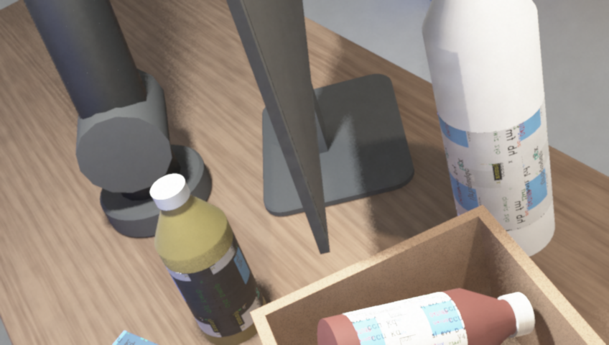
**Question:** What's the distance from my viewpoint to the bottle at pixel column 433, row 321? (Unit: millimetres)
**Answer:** 509 mm

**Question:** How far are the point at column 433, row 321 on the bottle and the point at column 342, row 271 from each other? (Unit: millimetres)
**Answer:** 101 mm

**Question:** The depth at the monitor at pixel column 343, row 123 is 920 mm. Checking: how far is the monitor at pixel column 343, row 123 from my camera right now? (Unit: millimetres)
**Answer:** 920 mm

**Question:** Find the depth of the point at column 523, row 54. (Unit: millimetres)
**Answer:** 576 mm

